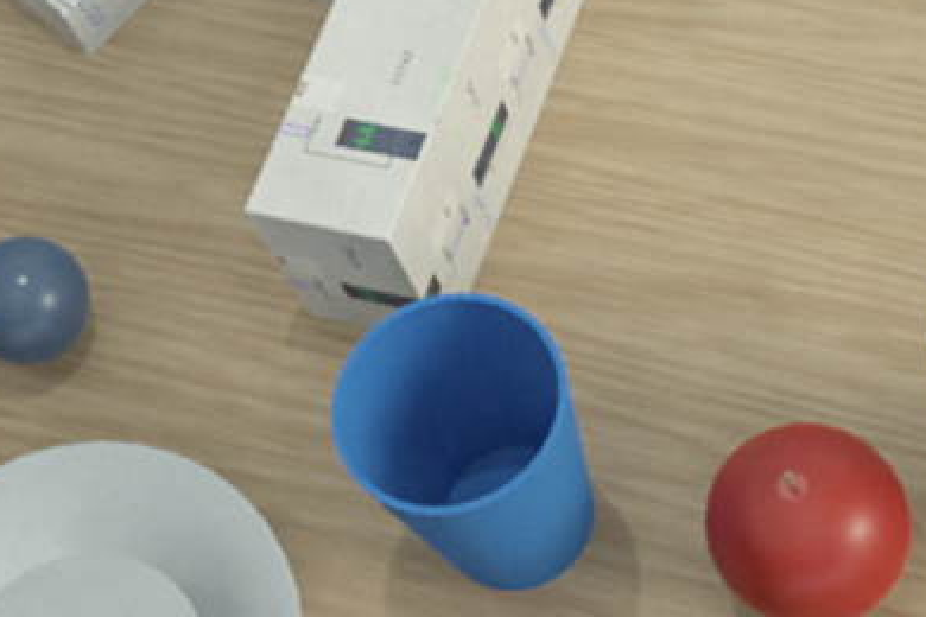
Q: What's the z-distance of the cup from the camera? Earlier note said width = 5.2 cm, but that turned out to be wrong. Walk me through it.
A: True span: about 8.6 cm
Edges: (347, 471), (575, 422)
Span in pixels = sqrt((575 - 347)^2 + (471 - 422)^2) = 233 px
Focal length: about 2710 px
Distance from the camera = focal length * true span / span in pixels = 2710 * 8.6 / 233 = 100.0 cm
